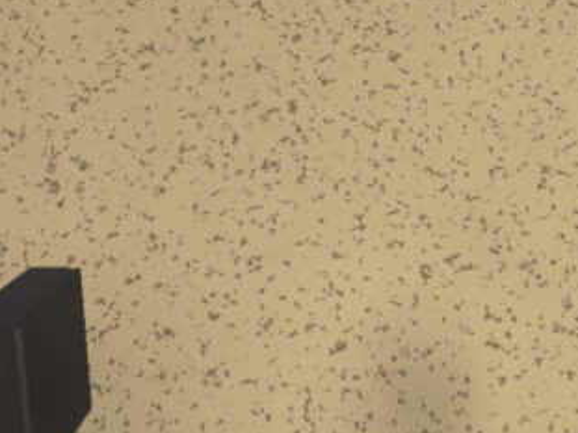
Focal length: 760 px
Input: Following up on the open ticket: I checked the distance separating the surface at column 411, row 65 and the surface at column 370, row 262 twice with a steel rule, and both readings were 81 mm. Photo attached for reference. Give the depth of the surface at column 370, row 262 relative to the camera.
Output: Depth: 271 mm.
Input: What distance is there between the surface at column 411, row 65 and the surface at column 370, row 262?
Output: Based on your figure, 81 mm.
